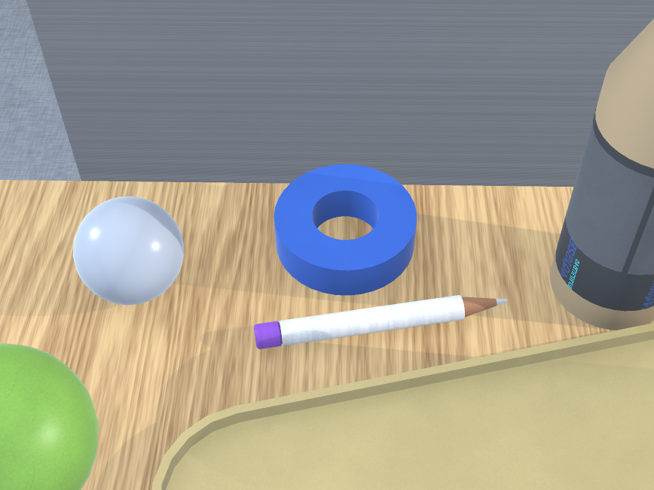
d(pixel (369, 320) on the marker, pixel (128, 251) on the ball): 11 centimetres
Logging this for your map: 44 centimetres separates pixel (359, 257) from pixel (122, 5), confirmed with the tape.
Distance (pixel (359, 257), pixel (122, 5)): 44 centimetres
